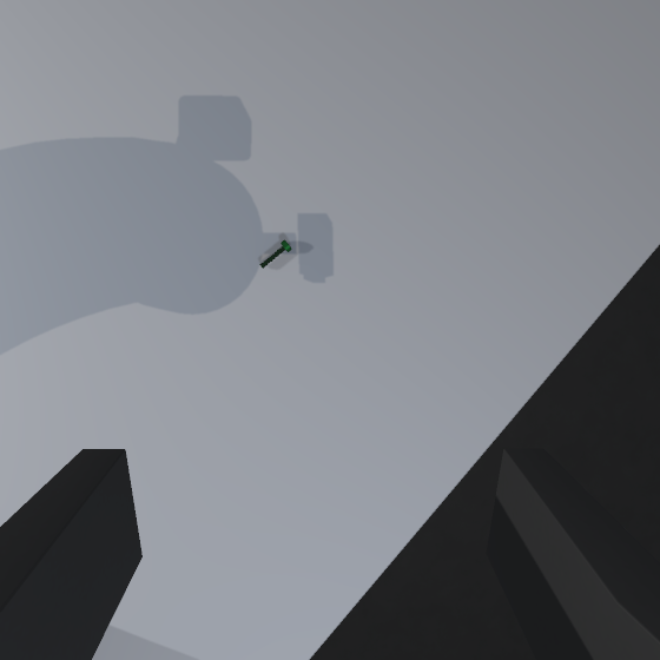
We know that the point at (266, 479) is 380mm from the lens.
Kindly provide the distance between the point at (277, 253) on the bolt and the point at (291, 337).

75mm

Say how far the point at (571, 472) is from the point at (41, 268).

1679mm

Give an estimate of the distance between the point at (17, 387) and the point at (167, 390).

125mm

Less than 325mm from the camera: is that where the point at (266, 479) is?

no

